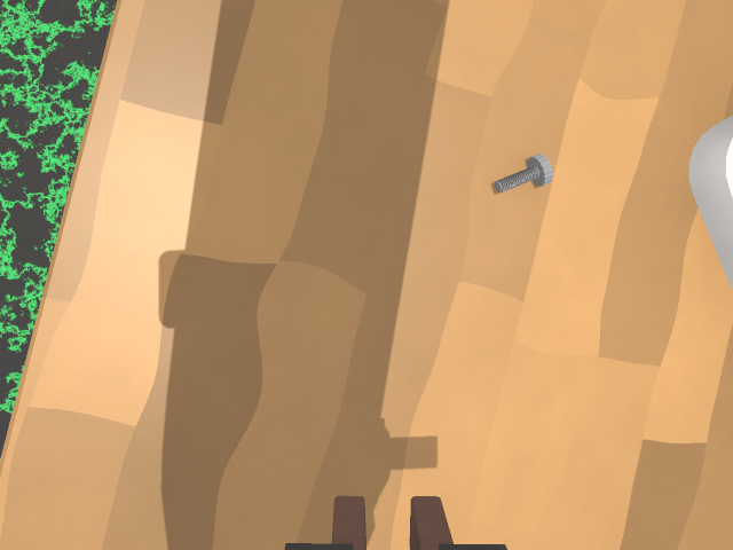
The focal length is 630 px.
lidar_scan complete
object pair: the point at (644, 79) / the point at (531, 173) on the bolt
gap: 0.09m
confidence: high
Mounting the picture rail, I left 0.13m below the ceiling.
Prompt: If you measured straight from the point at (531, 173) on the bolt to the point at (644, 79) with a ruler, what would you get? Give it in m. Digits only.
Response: 0.09

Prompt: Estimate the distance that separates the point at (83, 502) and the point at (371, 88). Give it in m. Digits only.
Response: 0.234

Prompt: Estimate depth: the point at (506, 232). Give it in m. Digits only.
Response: 0.329

